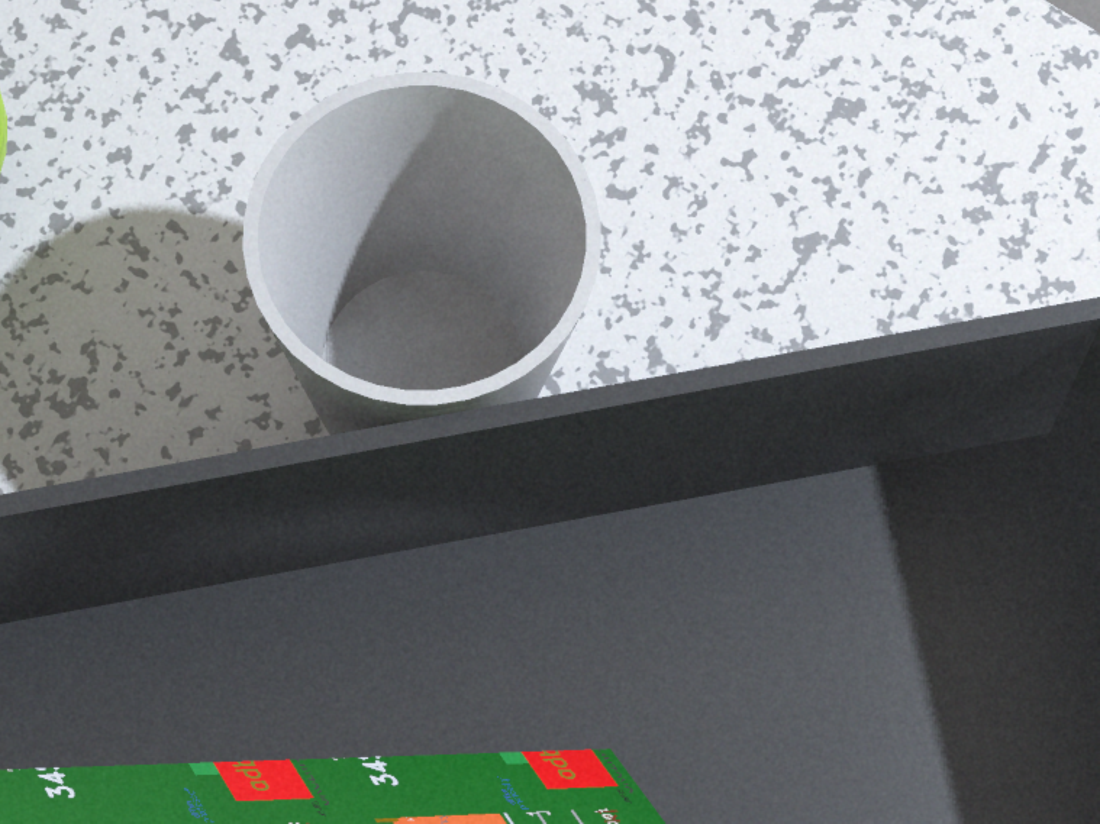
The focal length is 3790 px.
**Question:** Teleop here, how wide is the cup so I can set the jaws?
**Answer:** about 7.1 cm

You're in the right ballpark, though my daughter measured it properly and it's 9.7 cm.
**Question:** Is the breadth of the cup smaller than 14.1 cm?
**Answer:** yes

